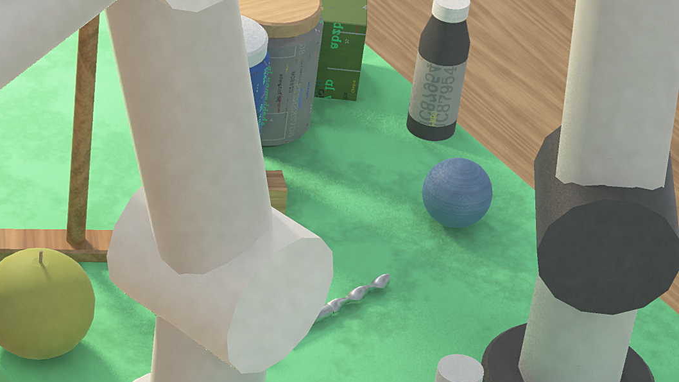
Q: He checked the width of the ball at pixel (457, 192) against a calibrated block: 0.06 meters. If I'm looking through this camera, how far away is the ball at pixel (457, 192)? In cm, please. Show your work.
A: Physical size ≈ 6.0 cm, as given
Edges: (432, 168), (482, 217)
Apparent size = √((482 - 432)² + (217 - 168)²) = 70 px
Focal length ≈ 2410 px
Distance = focal length · physical size / apparent size = 2410 · 6.0 / 70 = 206.6 cm
